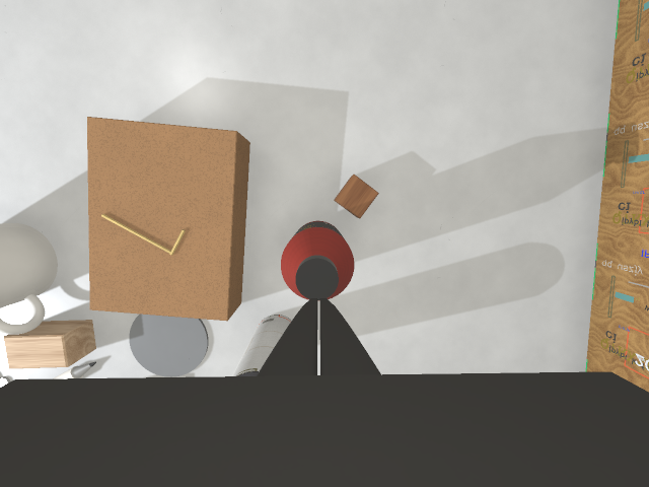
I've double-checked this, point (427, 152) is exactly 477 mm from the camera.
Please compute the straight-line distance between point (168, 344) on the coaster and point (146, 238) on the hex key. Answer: 205 mm
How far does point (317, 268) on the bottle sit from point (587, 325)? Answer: 535 mm
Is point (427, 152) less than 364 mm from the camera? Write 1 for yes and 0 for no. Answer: 0
